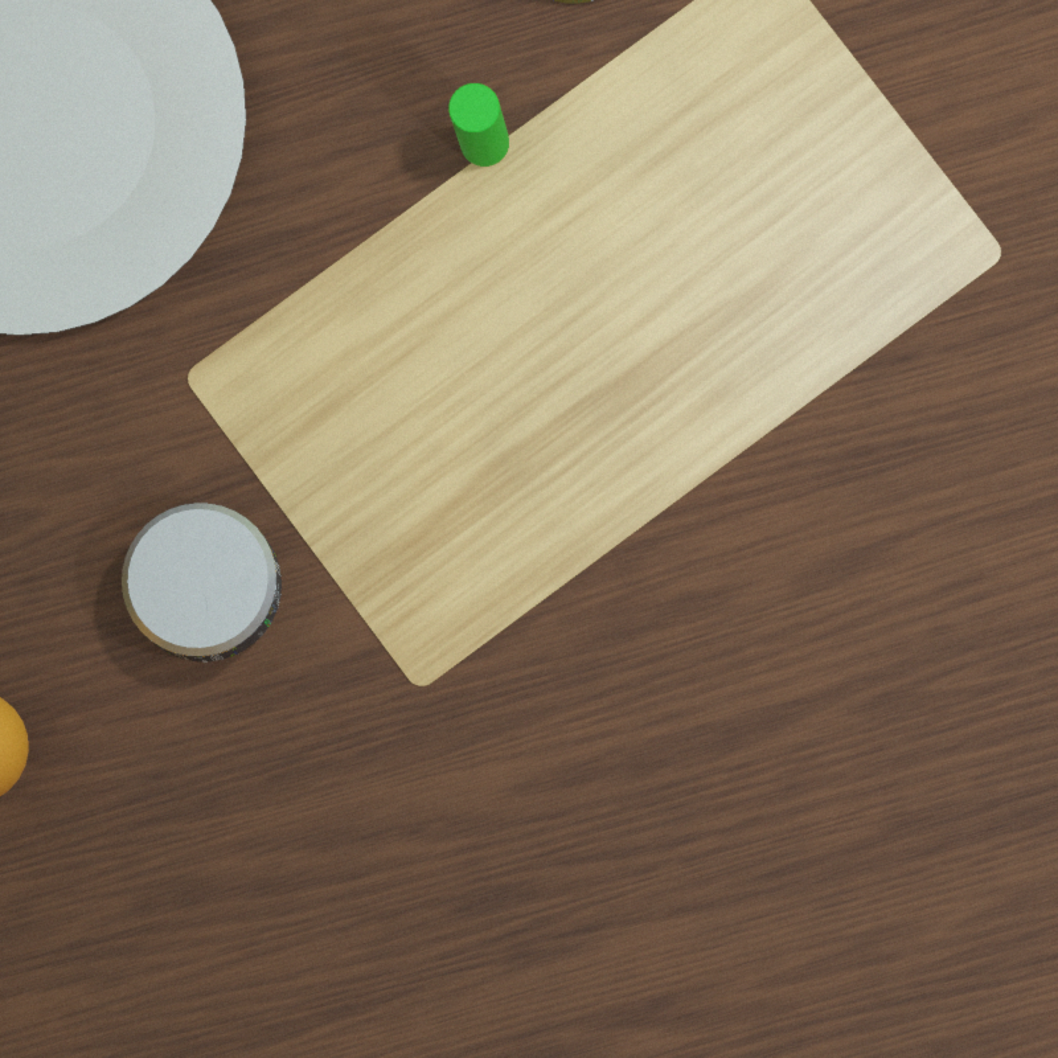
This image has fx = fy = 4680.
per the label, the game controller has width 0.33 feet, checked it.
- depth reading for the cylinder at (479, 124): 8.4 feet.
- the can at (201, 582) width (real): 0.3 feet.
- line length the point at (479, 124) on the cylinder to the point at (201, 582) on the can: 1 foot.
